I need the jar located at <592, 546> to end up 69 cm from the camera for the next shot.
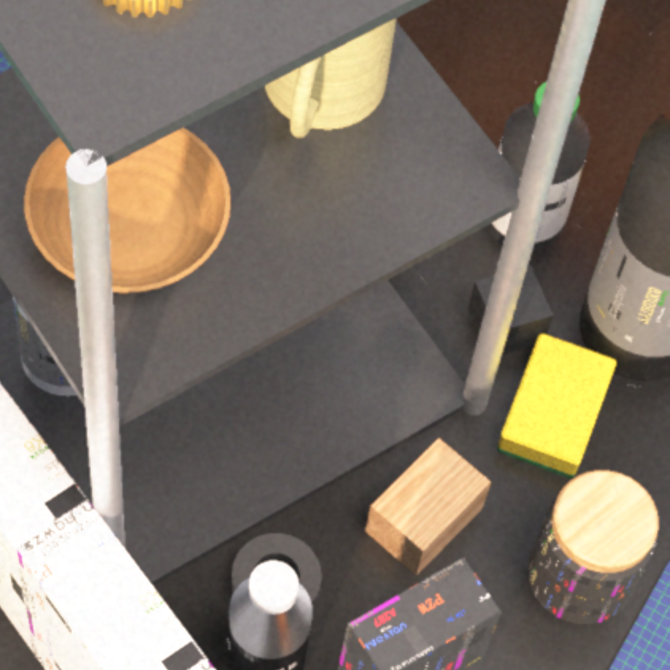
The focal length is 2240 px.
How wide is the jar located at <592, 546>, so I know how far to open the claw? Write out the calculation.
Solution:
Depth: about 146.9 cm
Opposite edges: (543, 522), (641, 571)
Size in the image = sqrt((641 - 543)^2 + (571 - 522)^2) = 110 px
True size = depth * size in the image / focal length = 146.9 * 110 / 2240 = 7.2 cm
